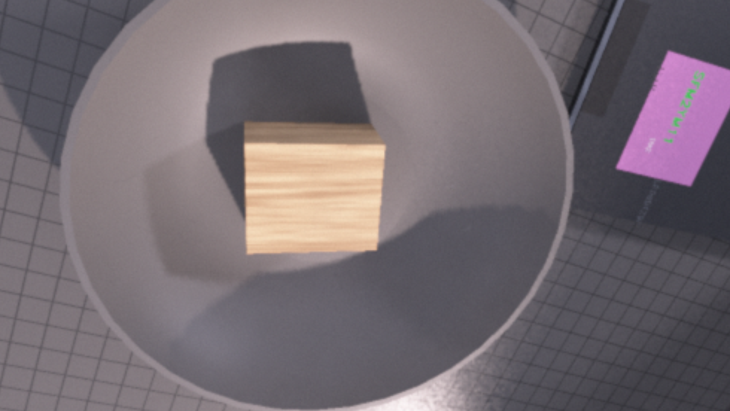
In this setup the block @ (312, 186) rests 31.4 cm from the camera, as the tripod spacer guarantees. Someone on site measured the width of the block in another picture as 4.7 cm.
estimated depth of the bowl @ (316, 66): 32.8 cm
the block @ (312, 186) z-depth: 31.4 cm
